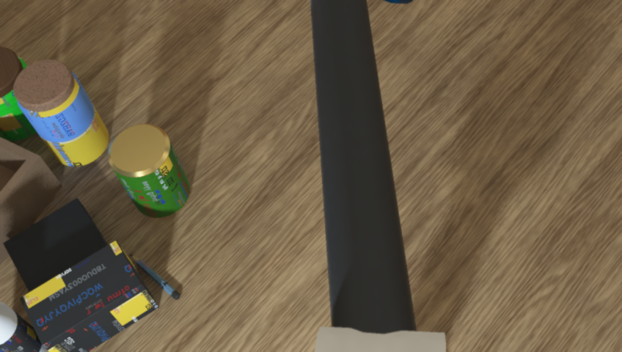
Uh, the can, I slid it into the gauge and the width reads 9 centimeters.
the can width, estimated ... 9 centimeters
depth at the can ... 113 centimeters
